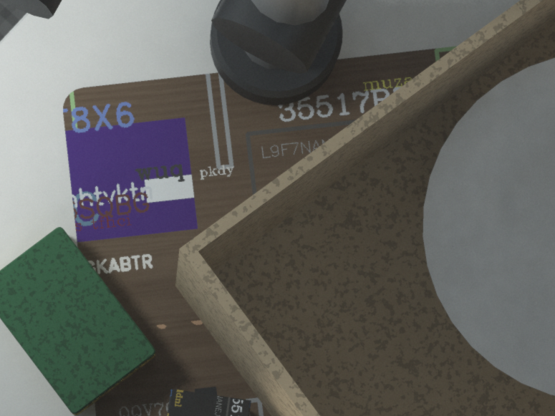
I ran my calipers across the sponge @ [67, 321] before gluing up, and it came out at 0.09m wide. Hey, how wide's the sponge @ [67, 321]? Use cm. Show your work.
Actual size = 9.0 cm (as stated)
So the width is 9.0 cm.
